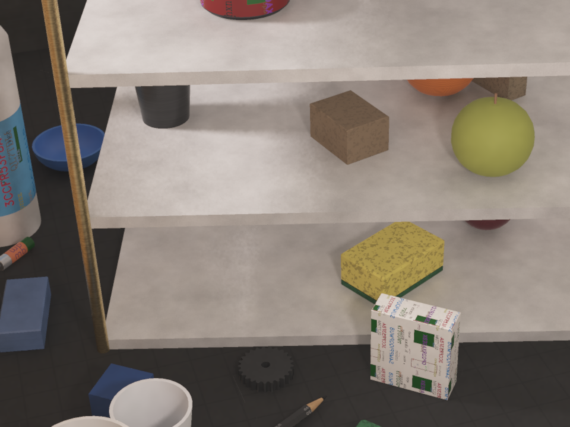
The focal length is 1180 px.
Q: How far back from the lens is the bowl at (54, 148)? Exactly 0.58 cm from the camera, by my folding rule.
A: That 0.58 cm doesn't fit this picture. I'd estimate 148.5 cm.
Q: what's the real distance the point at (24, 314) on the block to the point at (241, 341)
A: 22 cm
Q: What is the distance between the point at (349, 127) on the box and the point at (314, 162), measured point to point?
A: 5.2 cm
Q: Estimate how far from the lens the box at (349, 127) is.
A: 112.8 cm
